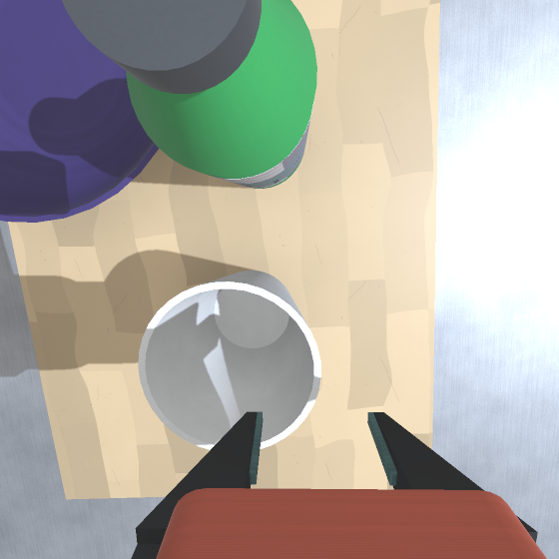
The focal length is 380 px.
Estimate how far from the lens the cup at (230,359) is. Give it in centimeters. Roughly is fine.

23

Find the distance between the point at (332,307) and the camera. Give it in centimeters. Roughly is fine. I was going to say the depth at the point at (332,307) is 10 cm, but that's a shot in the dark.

24

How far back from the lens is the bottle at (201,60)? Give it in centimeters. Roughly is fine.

6

